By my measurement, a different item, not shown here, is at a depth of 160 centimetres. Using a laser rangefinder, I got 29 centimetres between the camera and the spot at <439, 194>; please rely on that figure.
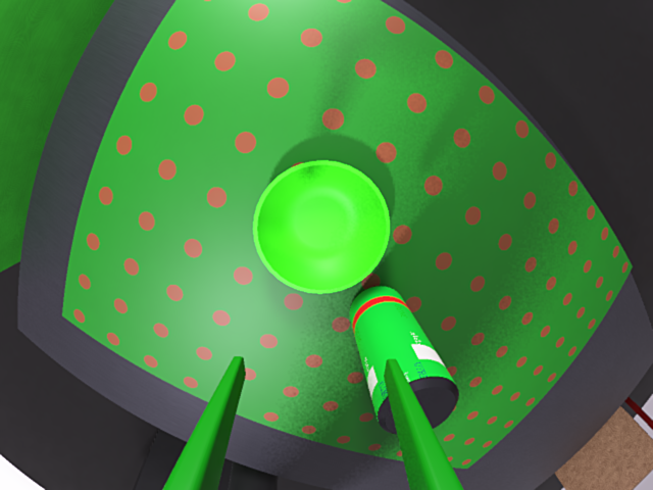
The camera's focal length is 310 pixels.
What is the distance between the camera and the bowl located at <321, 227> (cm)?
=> 28.7 centimeters
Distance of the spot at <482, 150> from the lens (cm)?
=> 27.9 centimeters
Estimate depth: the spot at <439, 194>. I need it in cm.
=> 29 centimeters
